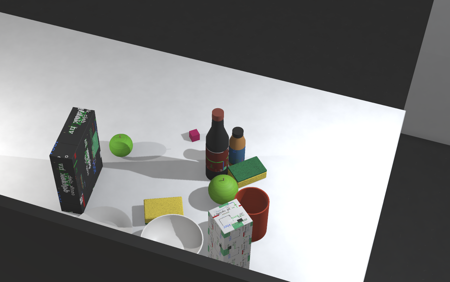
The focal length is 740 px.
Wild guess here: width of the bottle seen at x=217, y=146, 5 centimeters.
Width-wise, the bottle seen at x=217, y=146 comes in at 6 centimeters.
